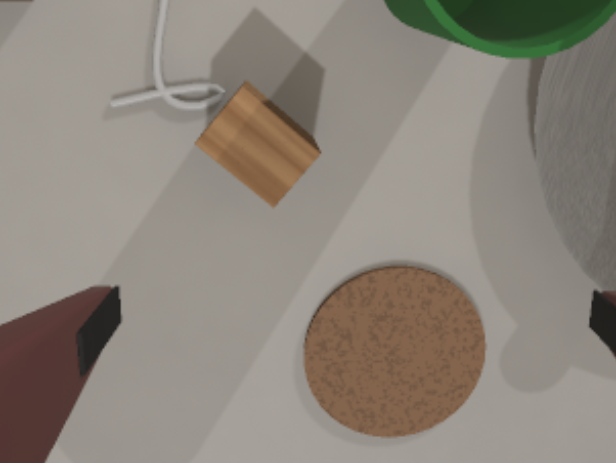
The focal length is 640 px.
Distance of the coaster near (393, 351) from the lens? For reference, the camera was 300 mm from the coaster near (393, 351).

300 mm.

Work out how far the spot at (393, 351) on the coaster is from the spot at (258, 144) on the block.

Approximately 125 mm.

